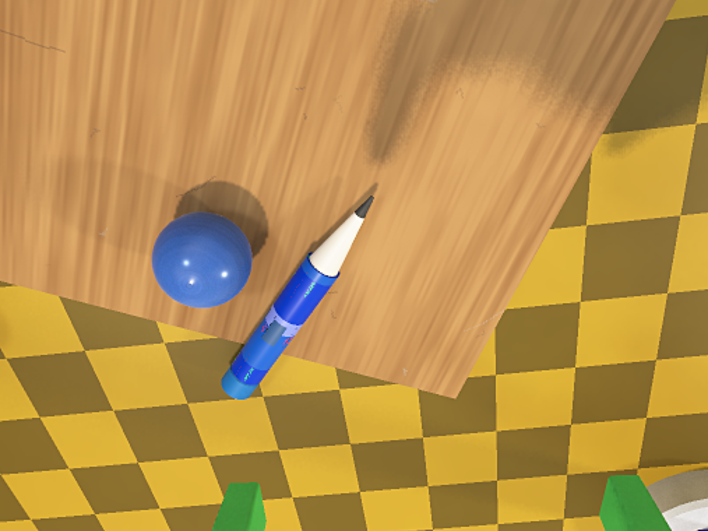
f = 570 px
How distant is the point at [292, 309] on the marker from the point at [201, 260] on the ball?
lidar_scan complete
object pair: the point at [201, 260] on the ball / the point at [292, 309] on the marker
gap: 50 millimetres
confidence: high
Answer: 50 millimetres
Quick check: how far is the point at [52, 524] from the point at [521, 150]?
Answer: about 349 millimetres
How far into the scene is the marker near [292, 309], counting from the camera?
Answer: about 248 millimetres
